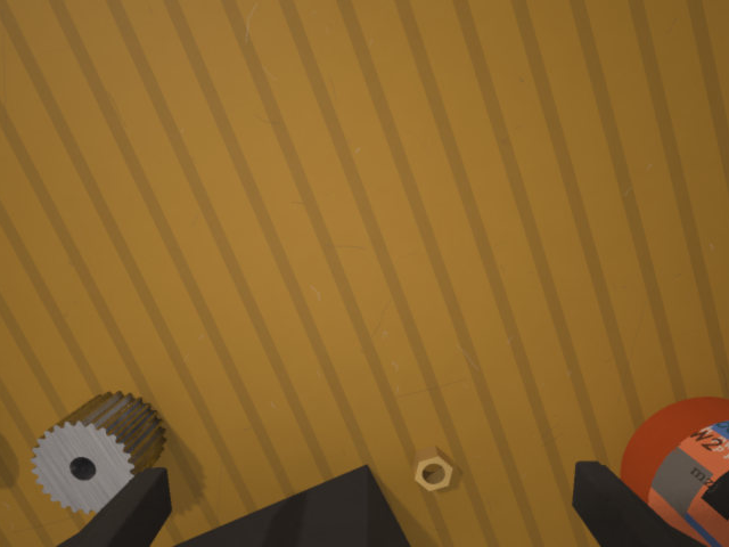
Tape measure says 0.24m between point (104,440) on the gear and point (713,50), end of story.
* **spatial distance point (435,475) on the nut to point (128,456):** 0.112m
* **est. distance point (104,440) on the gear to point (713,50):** 0.24m
